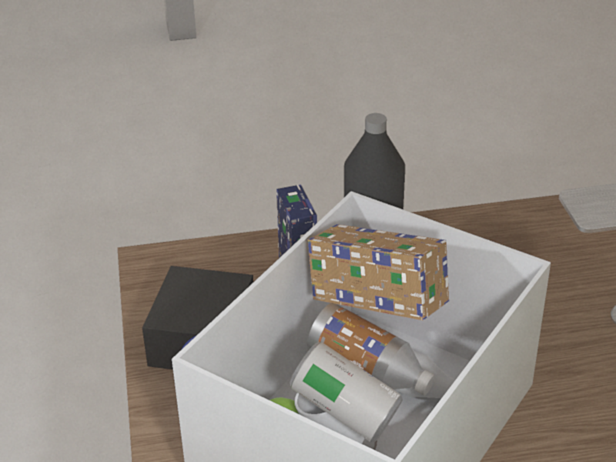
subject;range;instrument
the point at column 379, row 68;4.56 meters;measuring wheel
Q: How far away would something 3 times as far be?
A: 13.68 meters
